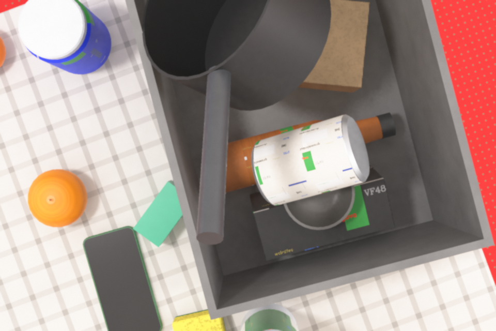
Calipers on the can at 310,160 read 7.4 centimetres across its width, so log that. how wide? 7.4 centimetres
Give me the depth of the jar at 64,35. 87.6 centimetres
